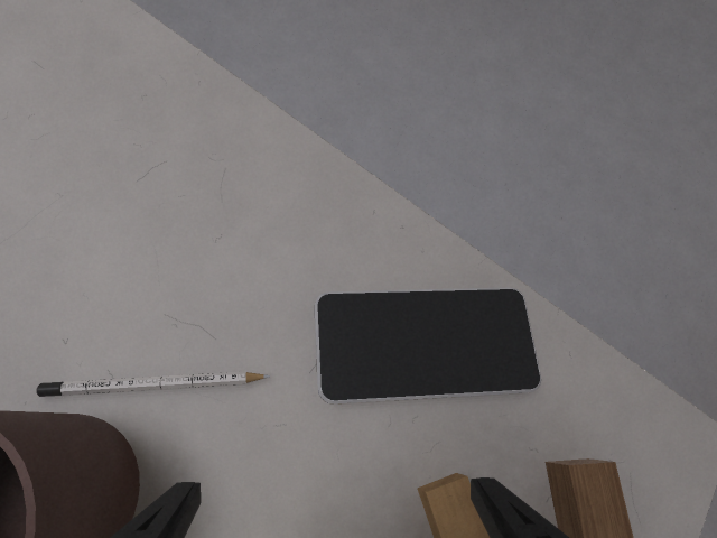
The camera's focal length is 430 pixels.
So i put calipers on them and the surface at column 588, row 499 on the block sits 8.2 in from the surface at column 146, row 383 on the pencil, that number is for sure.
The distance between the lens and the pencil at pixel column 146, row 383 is 7.7 in.
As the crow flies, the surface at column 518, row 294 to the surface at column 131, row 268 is 8.2 in.
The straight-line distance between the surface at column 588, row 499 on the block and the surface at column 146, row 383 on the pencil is 8.2 in.
